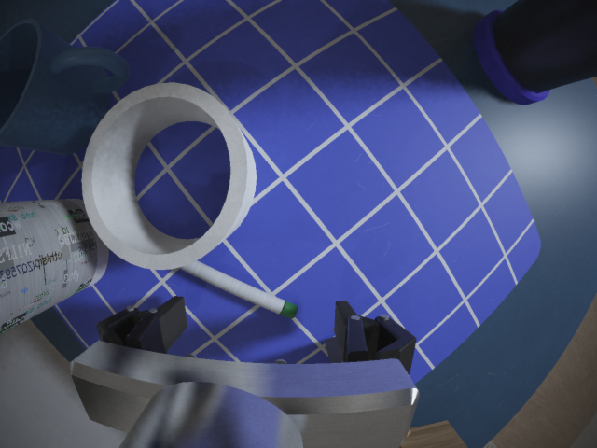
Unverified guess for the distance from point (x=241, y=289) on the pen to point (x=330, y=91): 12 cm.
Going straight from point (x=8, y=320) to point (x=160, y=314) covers 8.4 cm.
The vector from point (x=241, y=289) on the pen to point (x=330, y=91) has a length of 13.7 cm.
